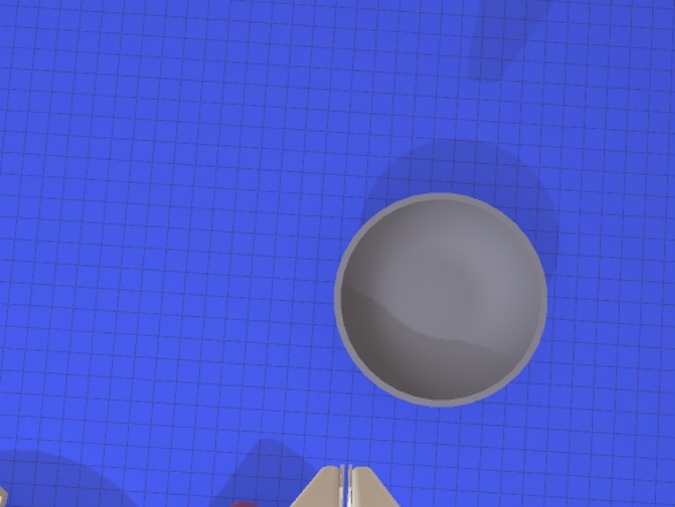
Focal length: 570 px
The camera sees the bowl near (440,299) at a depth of 27.1 centimeters.
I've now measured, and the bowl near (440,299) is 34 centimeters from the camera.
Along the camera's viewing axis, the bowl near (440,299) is 34 centimeters out.
